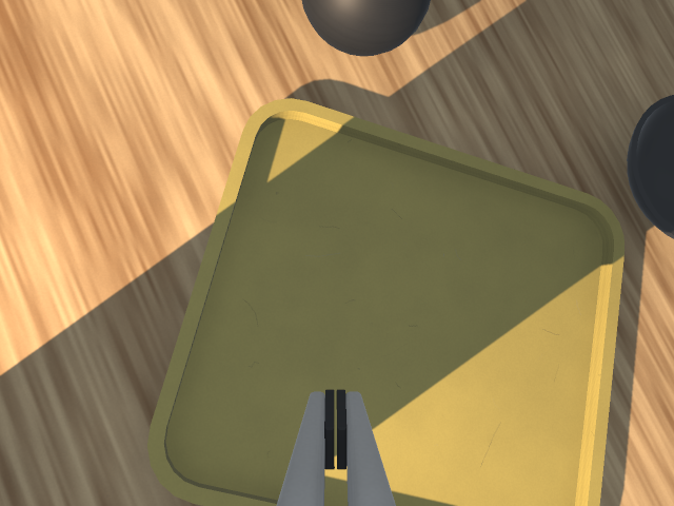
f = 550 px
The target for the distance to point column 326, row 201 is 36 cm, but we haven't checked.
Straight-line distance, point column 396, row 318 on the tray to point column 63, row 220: 15 cm.
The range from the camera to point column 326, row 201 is 25 cm.
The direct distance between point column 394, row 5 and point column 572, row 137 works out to 12 cm.
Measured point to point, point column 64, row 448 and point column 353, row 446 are 14 cm apart.
